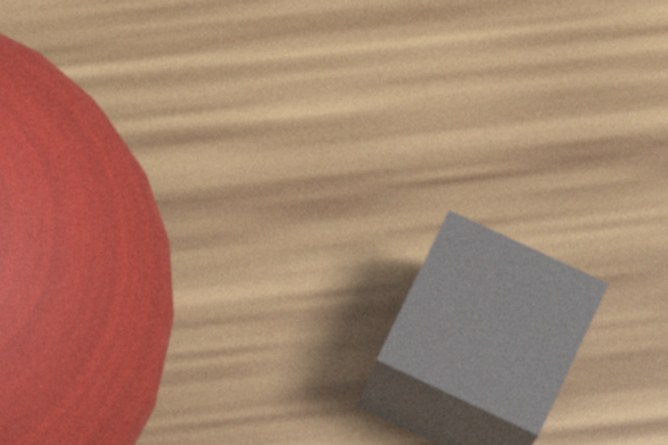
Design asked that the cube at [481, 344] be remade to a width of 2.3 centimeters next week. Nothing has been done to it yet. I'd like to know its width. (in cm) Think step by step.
Distance from the camera ≈ 41.9 cm
Endpoints: (402, 308), (563, 382)
Apparent span = sqrt((563 - 402)^2 + (382 - 308)^2) = 177 px
Focal length ≈ 2830 px
Actual span = distance from the camera * apparent span / focal length = 41.9 * 177 / 2830 = 2.6 cm
